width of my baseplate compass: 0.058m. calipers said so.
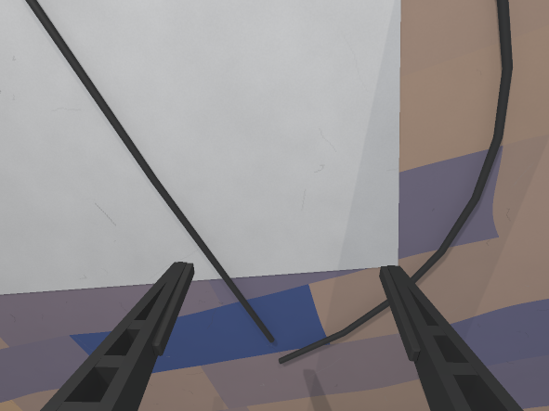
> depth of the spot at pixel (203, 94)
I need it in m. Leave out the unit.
0.16
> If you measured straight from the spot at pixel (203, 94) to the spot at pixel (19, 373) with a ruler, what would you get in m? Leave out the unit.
0.267
